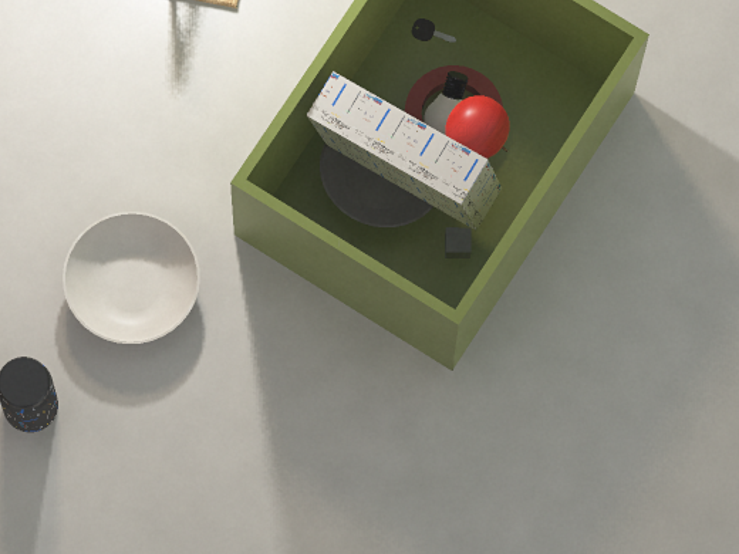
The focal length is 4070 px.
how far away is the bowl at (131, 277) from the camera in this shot Around 471cm
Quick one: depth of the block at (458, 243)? Around 470cm
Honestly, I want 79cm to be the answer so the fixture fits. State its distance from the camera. Around 470cm
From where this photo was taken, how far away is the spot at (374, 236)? Around 473cm
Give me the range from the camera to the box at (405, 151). Around 453cm
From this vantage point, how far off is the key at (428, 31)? Around 479cm
